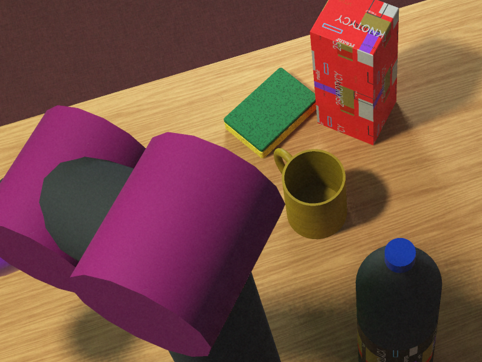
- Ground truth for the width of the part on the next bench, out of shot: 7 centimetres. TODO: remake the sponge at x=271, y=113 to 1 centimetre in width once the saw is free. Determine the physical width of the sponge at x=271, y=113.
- 7 centimetres
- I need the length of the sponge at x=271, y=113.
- 11 centimetres
